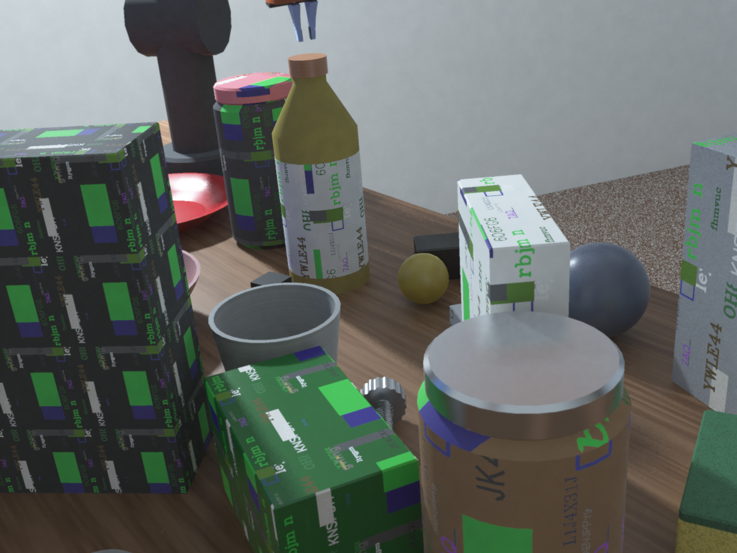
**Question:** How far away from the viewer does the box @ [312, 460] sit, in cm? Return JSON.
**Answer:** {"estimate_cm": 37}

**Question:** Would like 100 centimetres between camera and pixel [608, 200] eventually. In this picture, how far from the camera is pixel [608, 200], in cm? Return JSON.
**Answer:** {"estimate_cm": 341.9}

